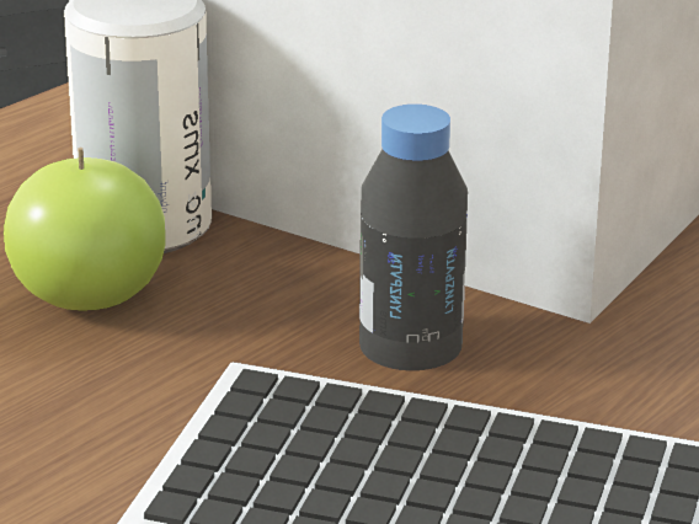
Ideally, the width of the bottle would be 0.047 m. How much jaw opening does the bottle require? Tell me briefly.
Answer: Something like 0.046 m.
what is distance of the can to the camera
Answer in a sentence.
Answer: I'd estimate 0.979 m.
